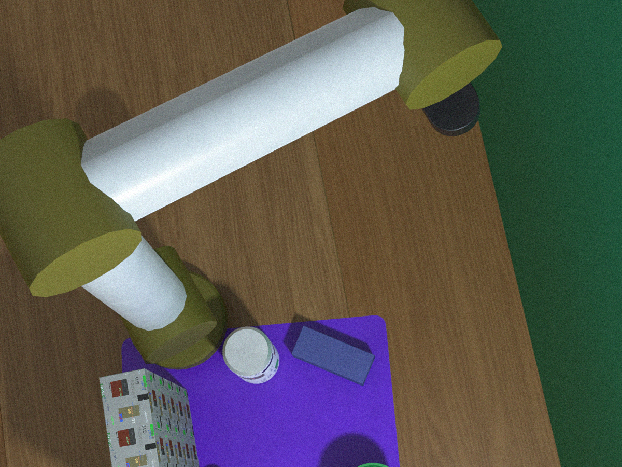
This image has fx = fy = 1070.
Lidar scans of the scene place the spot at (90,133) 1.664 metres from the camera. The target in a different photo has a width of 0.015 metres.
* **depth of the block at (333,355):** 1.523 metres.
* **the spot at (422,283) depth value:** 2.288 metres.
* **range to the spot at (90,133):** 1.664 metres.
